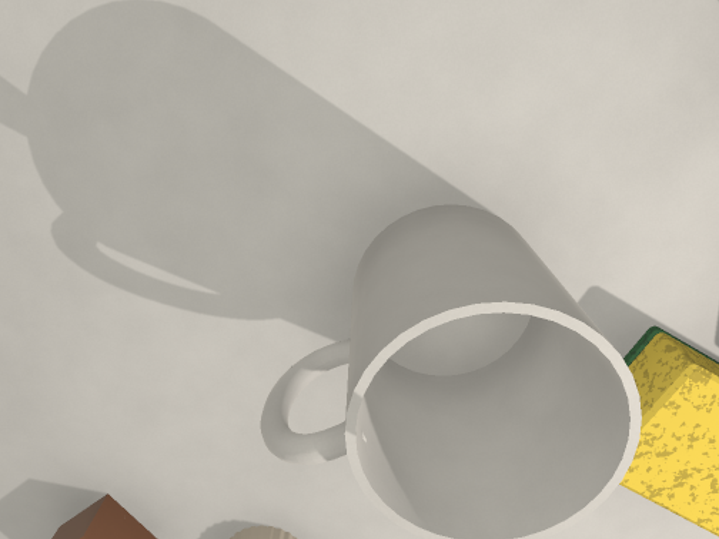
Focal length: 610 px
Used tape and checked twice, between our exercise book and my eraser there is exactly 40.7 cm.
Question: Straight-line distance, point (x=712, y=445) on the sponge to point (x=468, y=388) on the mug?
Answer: About 9.9 cm.

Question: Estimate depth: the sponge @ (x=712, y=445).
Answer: About 25 cm from the camera.

